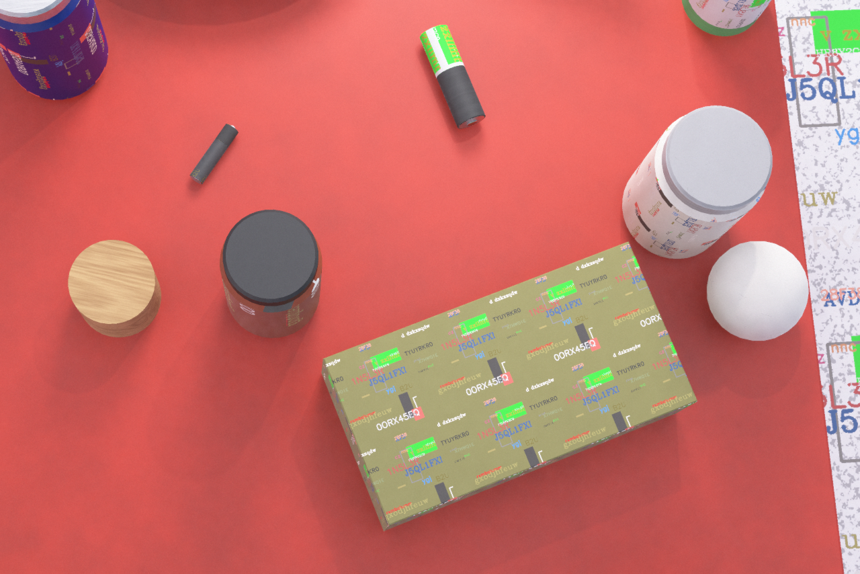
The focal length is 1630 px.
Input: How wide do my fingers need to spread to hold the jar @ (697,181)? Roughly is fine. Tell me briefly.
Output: Looks like 0.07 m.
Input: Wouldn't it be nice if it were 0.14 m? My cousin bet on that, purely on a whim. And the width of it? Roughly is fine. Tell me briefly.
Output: About 0.07 m across.
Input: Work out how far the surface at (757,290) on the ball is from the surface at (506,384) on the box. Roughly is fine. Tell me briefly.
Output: approx 0.18 m
